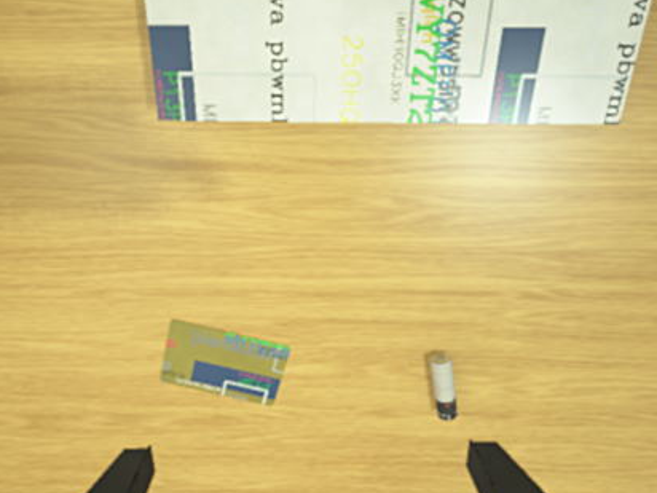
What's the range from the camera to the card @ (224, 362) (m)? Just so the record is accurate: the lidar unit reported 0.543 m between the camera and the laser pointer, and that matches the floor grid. 0.335 m
